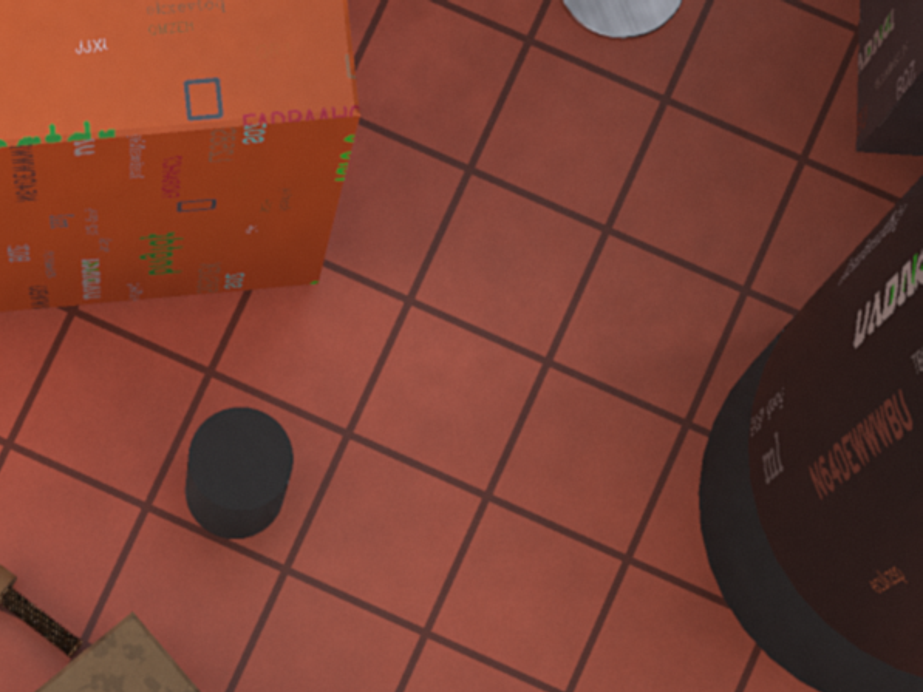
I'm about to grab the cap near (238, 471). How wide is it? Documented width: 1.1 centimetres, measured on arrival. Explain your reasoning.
Physical size = 1.1 cm (as stated)
Answer: 1.1 cm
